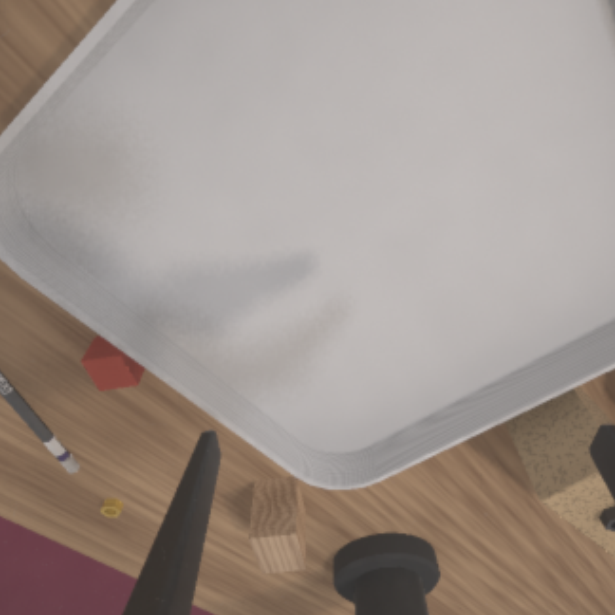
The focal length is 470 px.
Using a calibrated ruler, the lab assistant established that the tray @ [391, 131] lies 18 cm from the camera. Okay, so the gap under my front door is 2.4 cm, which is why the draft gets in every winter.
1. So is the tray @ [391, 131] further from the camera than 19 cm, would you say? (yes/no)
No.
